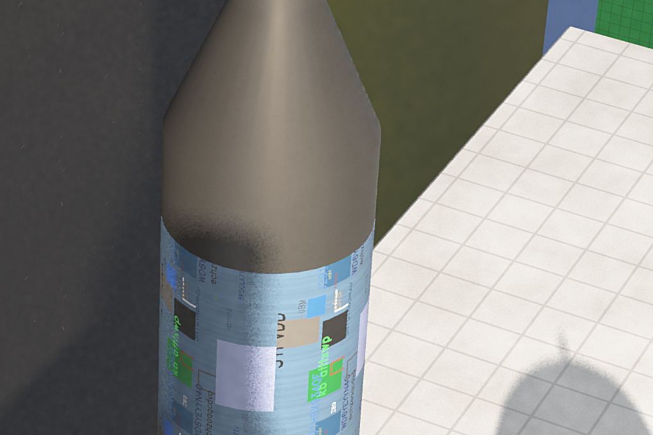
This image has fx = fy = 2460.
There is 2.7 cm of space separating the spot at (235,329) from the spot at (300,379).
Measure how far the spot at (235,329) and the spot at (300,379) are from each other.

It's 2.7 cm.

